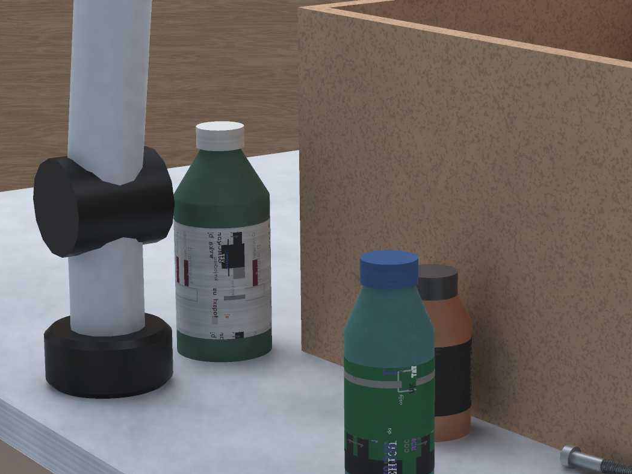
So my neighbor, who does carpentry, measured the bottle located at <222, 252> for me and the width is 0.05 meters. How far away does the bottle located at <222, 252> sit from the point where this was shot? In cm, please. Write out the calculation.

True size ~ 5.0 cm (given)
Edge pixels: (174, 242), (270, 240)
Apparent size = sqrt((270 - 174)**2 + (242 - 240)**2) = 96 px
Focal length ~ 2190 px
Distance = focal length * true size / apparent size = 2190 * 5.0 / 96 = 114.1 cm
